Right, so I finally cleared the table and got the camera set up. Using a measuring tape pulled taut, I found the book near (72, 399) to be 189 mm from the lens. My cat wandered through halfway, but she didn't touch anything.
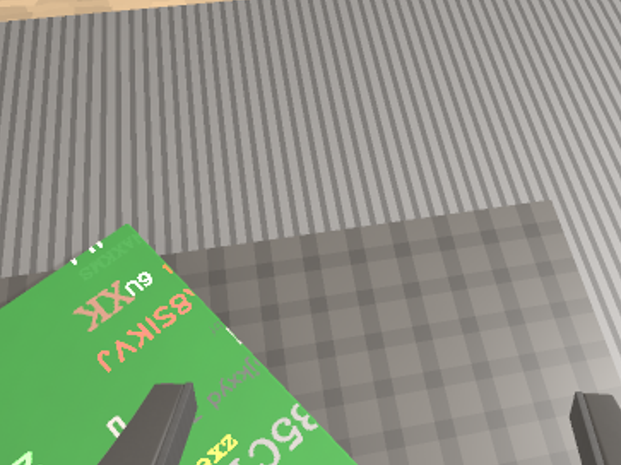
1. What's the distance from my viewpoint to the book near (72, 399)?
189 mm
